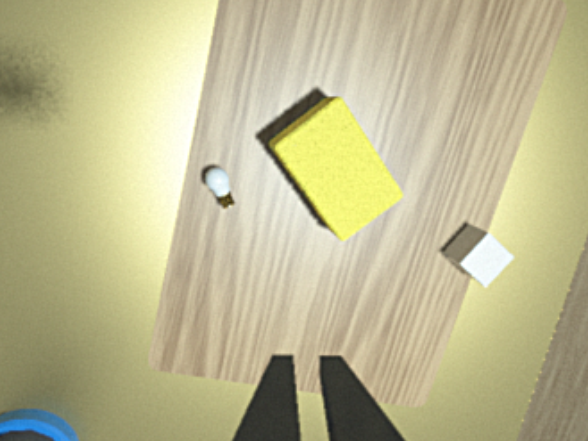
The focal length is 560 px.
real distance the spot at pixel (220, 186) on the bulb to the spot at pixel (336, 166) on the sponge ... 4 inches
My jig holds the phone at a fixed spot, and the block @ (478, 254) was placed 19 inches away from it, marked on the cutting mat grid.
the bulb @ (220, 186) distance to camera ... 17 inches
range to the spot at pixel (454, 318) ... 21 inches
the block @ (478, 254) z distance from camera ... 19 inches
